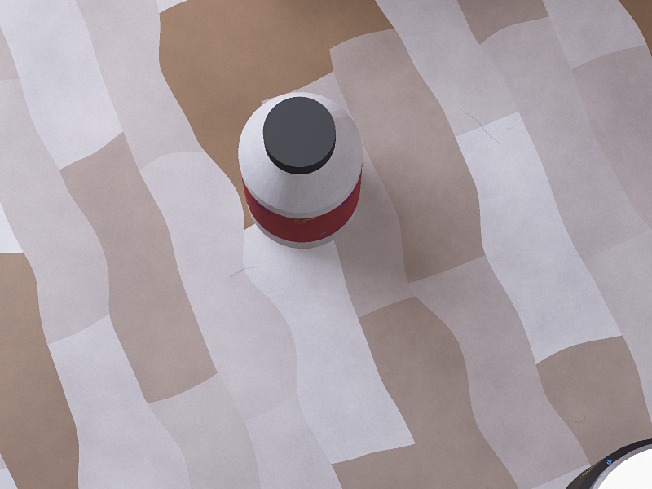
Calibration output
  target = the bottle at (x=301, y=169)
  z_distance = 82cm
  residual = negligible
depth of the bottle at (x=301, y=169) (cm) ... 82
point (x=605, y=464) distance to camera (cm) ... 82
